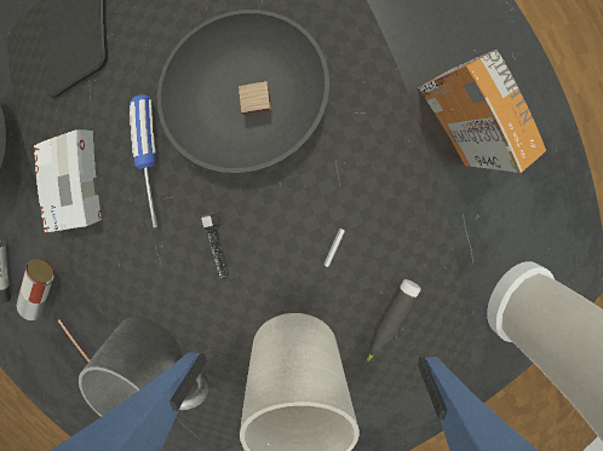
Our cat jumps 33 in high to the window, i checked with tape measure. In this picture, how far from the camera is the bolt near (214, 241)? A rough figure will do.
The camera is 9 in from the bolt near (214, 241).
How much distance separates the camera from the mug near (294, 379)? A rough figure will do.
Around 6 in.
